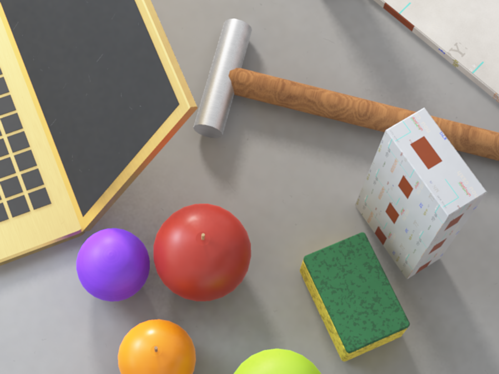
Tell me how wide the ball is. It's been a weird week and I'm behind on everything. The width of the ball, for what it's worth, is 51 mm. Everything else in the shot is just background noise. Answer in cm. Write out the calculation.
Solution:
Physical size = 5.1 cm (your figure)
No estimate is needed, so the answer is 5.1 cm.
